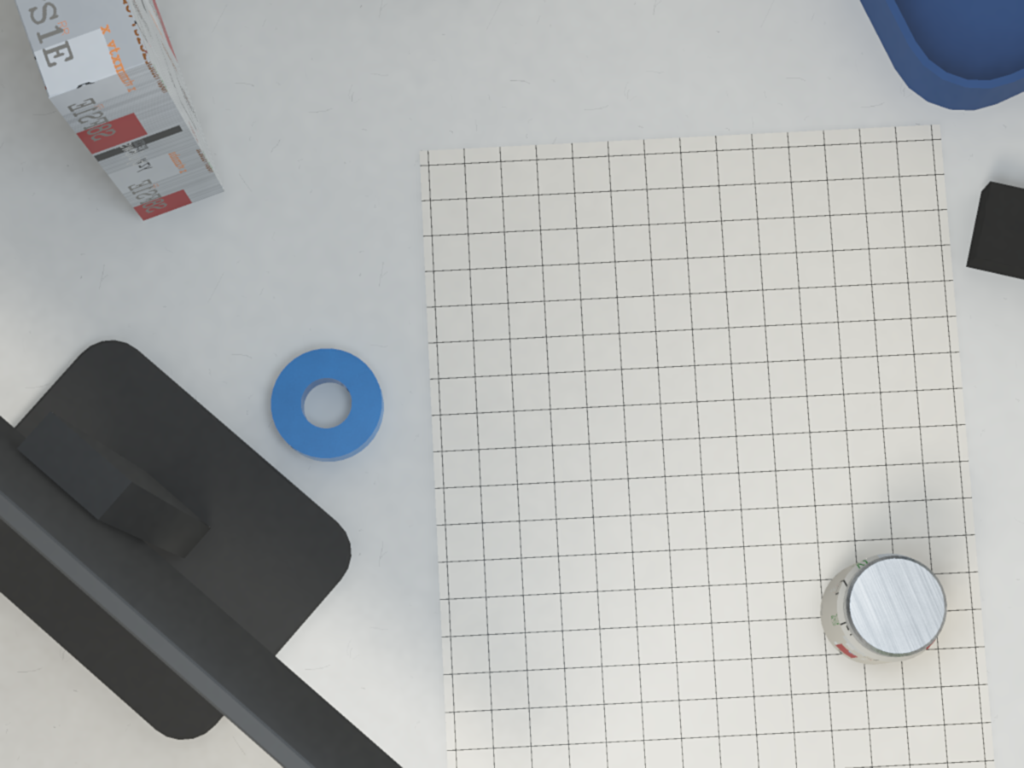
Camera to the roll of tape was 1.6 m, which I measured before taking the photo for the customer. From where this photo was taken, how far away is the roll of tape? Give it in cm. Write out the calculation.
Depth = 160.0 cm, as given
No estimate is needed, so the answer is 160.0 cm.
